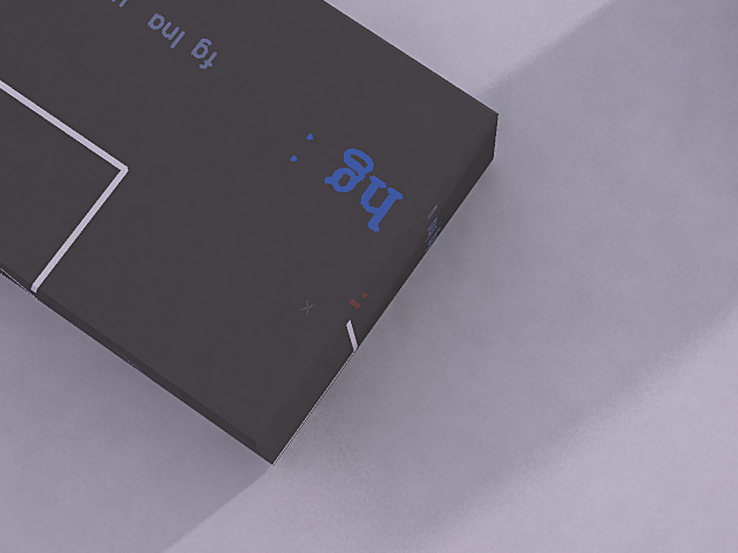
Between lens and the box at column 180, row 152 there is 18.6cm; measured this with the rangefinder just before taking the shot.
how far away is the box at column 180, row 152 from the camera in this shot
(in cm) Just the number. 18.6
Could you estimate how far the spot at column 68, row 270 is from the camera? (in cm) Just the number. 18.3
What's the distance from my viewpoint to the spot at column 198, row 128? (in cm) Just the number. 18.7
